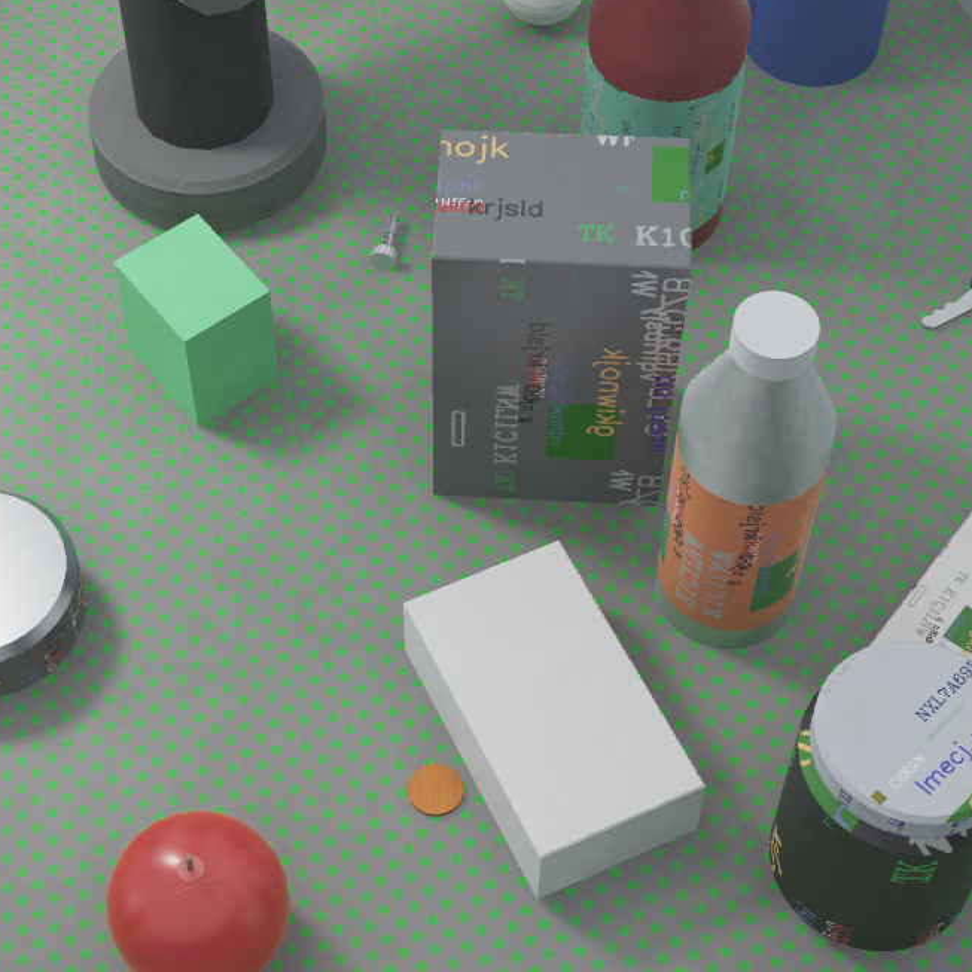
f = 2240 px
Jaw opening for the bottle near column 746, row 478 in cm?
5.5
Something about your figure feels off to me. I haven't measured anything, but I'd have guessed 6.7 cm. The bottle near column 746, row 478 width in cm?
5.5
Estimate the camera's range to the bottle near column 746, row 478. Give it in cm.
81.4
